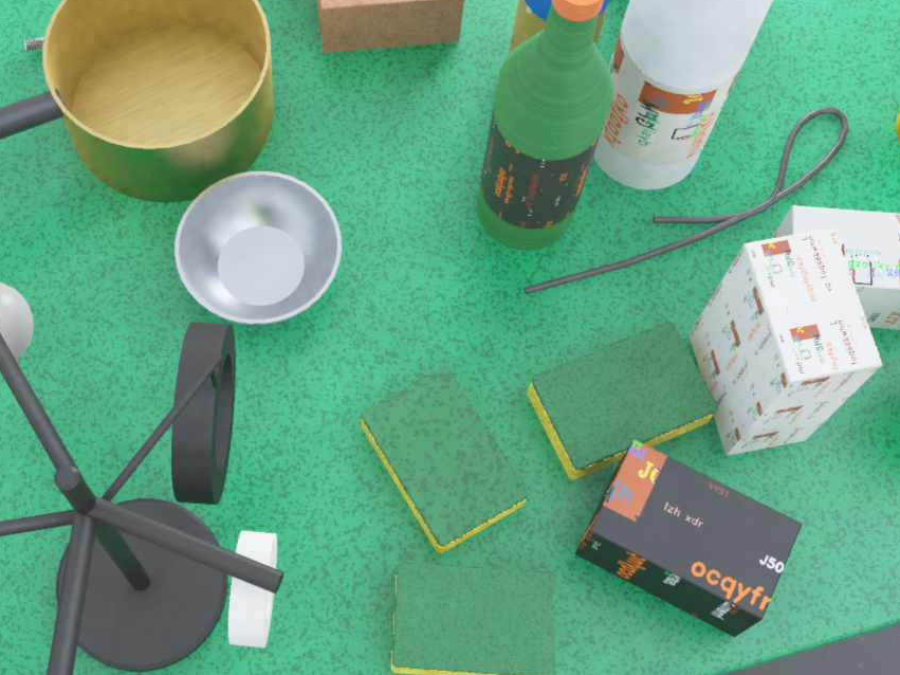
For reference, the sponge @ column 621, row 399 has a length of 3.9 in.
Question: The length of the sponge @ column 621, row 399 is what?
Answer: 3.9 in

